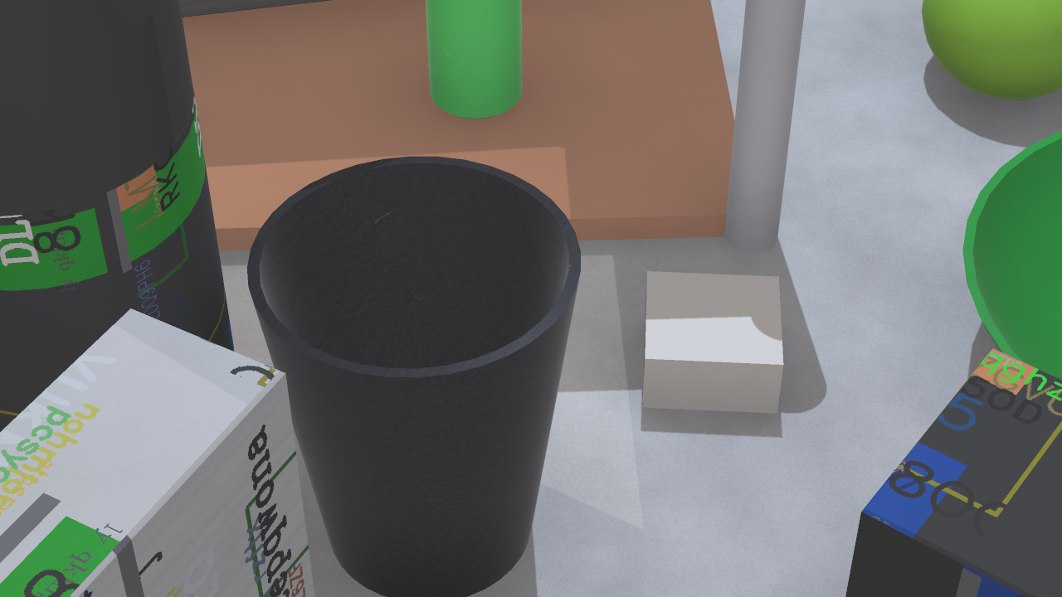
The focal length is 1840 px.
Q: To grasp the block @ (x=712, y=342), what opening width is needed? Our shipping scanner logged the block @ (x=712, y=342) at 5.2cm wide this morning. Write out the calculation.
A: Actual size: about 5.2 cm, as given
Answer: 5.2 cm
